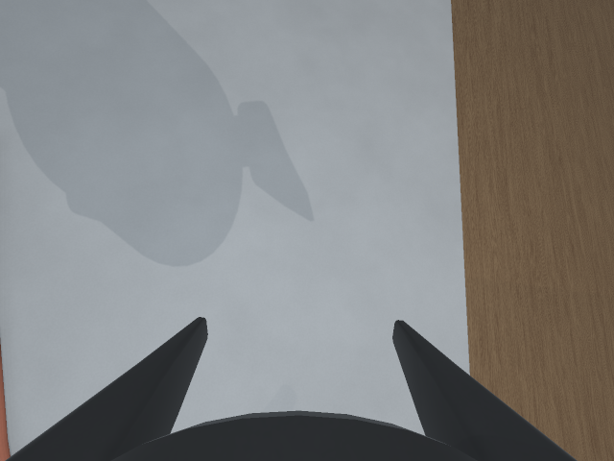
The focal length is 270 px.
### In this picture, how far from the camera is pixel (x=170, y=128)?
15.1 cm

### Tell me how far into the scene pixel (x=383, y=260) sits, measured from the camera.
15.6 cm

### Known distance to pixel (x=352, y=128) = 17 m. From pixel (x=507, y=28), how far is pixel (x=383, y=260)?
232.8 cm

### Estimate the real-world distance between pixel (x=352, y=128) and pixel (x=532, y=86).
208.9 cm

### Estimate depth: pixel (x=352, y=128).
That 17 m doesn't fit this picture. I'd estimate 17.4 cm.

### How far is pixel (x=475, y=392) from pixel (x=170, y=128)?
17.3 cm

